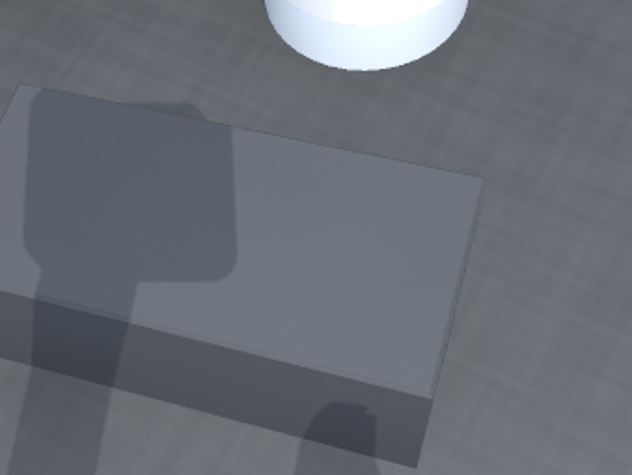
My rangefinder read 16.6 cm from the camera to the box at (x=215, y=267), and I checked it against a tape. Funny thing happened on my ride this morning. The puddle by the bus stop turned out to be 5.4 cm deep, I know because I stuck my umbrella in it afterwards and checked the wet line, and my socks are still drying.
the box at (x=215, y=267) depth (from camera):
16.6 cm
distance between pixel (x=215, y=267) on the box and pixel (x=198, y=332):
1.2 cm
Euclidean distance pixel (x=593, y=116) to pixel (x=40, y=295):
12.8 cm
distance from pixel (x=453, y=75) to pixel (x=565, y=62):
2.5 cm
